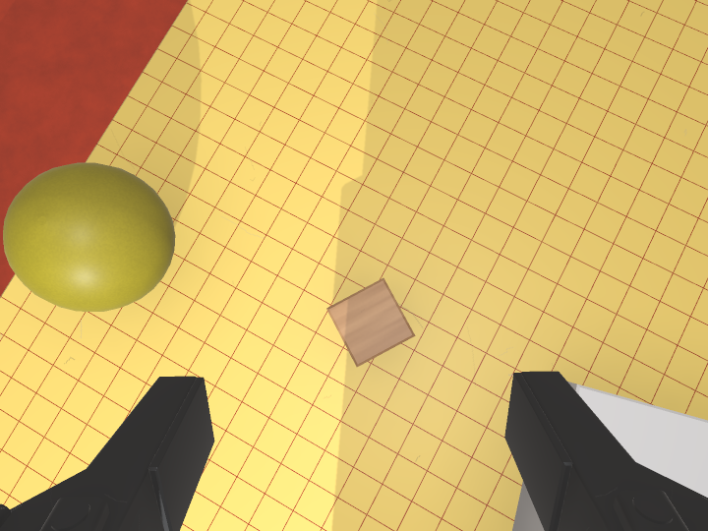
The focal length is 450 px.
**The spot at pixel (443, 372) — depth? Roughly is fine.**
Seen from the camera, the spot at pixel (443, 372) lies at a depth of 19 centimetres.

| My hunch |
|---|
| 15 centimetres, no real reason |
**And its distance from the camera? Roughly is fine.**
The distance between the lens and the spot at pixel (443, 372) is 19 centimetres.

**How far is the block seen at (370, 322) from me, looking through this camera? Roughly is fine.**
Relative to the camera, the block seen at (370, 322) sits at a depth of 17 centimetres.

